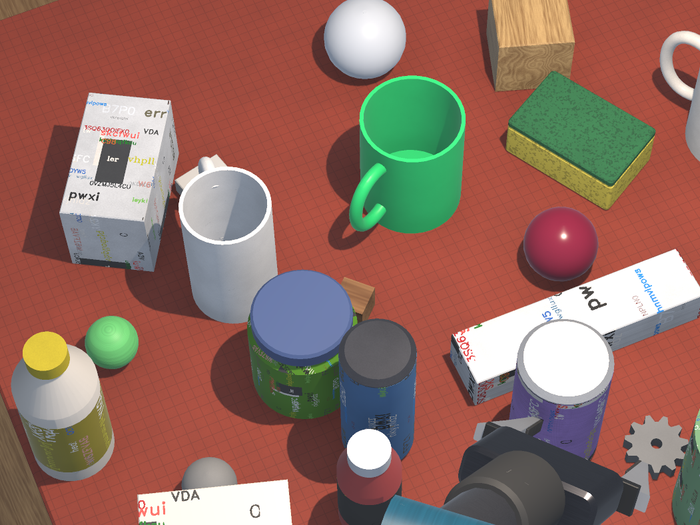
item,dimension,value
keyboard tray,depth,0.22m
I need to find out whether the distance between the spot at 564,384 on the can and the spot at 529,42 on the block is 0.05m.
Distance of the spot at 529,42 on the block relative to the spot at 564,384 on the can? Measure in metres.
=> roughly 0.34m
